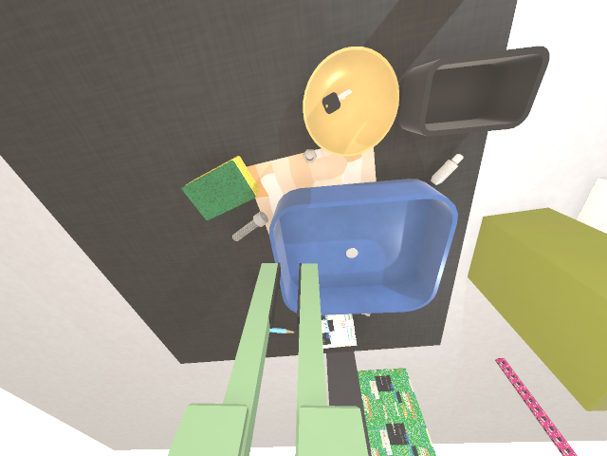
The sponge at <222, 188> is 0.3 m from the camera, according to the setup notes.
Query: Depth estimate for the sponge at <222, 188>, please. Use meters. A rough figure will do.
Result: The camera is 0.3 m from the sponge at <222, 188>.
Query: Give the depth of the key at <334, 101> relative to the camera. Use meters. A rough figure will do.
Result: The camera is 0.26 m from the key at <334, 101>.
